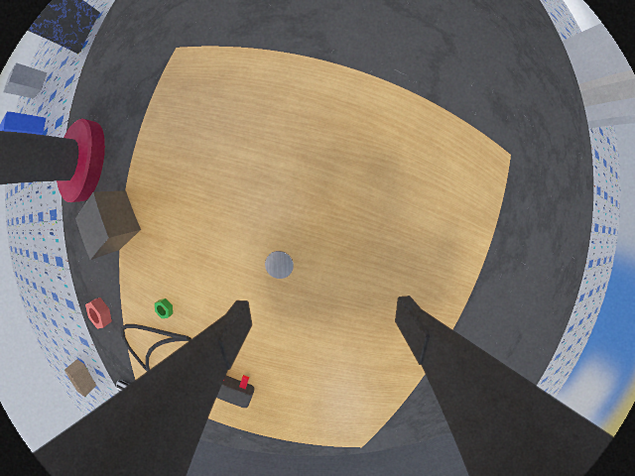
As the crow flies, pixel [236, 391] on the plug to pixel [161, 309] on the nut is 10.3 cm.
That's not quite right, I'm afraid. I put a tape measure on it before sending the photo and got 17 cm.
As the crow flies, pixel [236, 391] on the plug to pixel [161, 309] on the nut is 17 cm.
